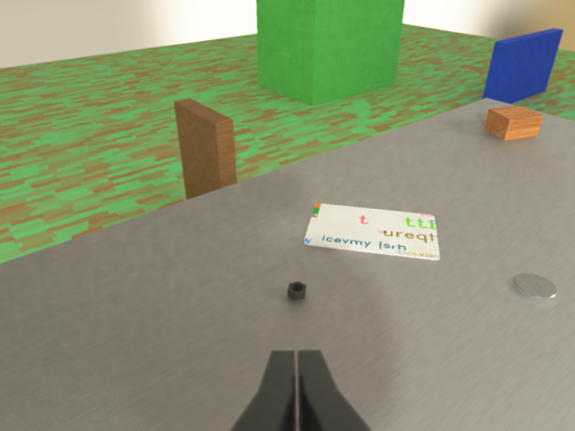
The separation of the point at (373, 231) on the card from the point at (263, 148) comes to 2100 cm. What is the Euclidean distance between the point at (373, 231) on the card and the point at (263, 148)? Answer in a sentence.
About 2079 mm, going by the photo. Is 2100 cm a typo?
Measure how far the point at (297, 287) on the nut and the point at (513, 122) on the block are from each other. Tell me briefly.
Somewhere around 311 mm.
